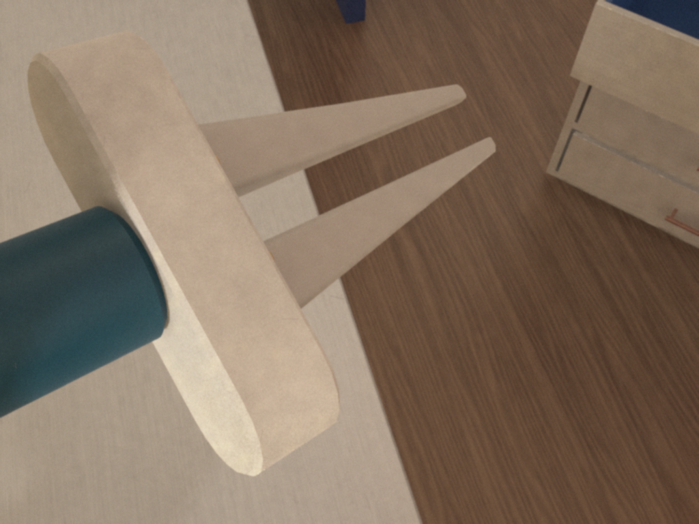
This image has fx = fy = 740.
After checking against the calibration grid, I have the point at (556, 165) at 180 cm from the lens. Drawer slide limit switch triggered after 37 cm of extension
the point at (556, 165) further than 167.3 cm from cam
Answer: Yes.
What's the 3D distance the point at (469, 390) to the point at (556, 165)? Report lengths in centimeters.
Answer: 62.8 cm.
